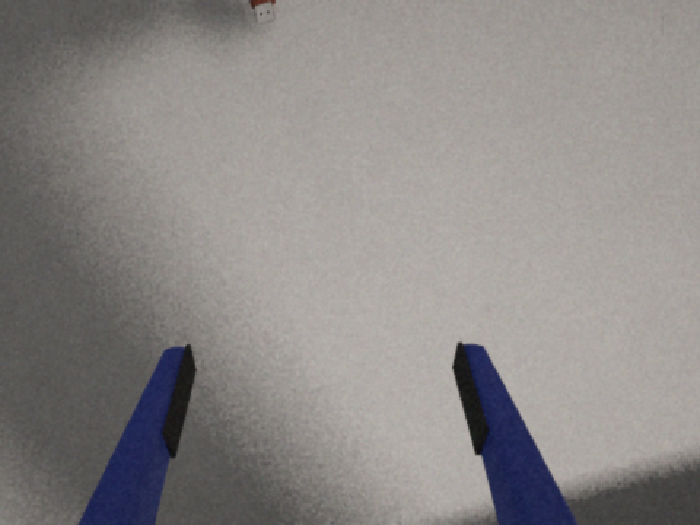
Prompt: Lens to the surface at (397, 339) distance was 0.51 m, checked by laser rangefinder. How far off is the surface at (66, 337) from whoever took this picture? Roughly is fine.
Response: 0.54 m

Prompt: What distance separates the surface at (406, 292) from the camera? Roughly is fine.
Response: 0.5 m

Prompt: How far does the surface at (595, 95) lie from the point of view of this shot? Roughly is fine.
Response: 0.47 m

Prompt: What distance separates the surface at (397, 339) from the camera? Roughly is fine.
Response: 0.51 m

